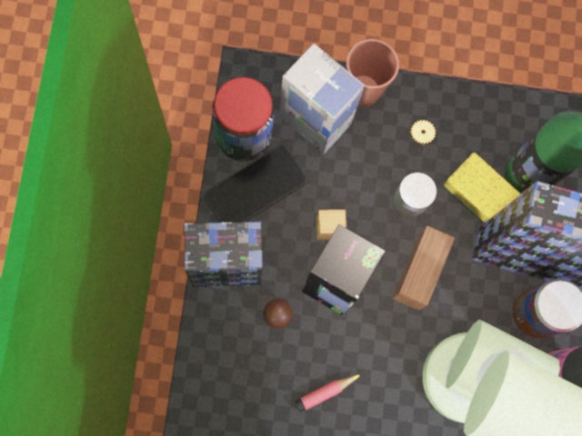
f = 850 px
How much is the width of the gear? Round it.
4 cm
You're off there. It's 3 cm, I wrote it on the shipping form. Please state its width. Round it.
3 cm
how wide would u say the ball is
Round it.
3 cm
